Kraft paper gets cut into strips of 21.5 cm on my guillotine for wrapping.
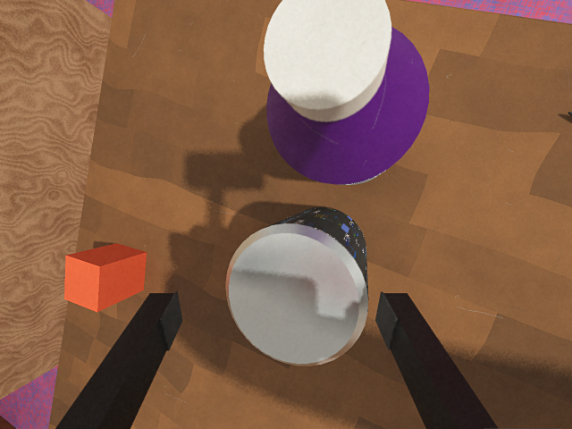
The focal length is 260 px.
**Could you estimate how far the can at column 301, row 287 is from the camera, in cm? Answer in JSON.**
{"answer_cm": 12.5}

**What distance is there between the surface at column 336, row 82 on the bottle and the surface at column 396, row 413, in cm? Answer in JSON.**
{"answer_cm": 27.9}

